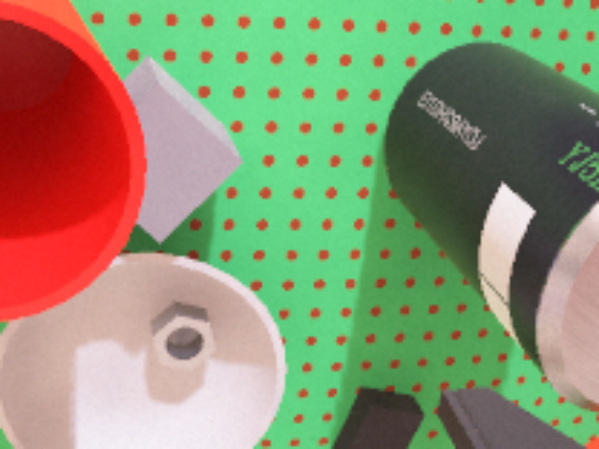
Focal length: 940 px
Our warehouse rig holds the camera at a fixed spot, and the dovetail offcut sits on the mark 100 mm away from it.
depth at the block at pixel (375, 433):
345 mm
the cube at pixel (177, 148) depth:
260 mm
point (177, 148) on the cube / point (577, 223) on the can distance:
114 mm
